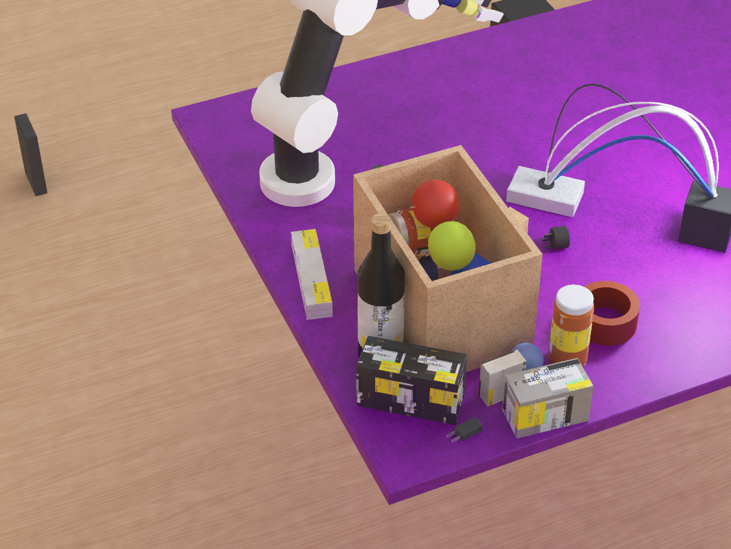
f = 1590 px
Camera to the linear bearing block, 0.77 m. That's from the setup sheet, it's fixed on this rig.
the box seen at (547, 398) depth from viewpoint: 2.5 m
